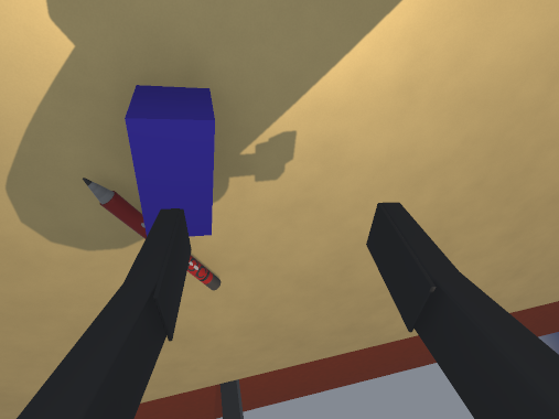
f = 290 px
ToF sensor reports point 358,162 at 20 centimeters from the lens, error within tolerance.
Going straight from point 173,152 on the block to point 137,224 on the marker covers 8 centimeters.
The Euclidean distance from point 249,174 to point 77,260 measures 14 centimeters.
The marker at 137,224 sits 17 centimeters from the camera.
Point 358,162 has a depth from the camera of 20 centimeters.
